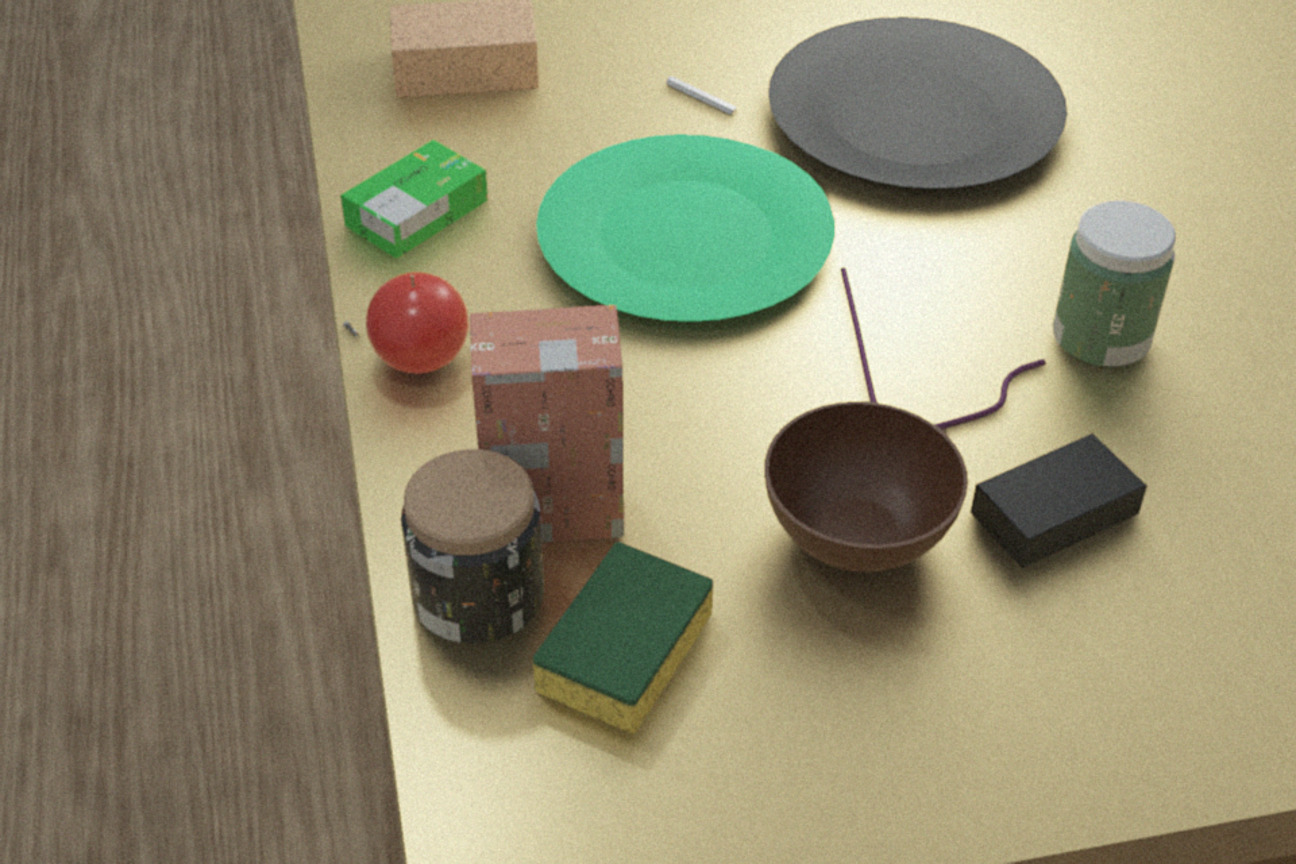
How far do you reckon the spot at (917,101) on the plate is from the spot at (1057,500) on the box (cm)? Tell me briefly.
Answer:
Around 52cm, point to point.
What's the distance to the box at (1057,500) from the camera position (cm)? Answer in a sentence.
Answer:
It's roughly 124cm from the lens.
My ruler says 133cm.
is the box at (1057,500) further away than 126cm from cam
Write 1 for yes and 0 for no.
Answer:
1
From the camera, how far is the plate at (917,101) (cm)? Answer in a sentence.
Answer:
The depth is 174cm.
